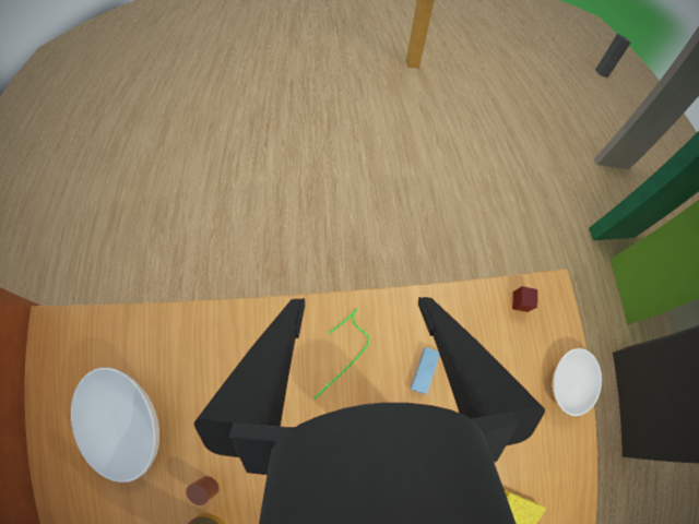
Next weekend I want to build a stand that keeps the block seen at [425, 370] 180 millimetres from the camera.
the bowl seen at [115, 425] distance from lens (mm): 384
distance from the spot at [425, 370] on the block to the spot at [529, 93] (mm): 2146
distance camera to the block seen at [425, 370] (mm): 436
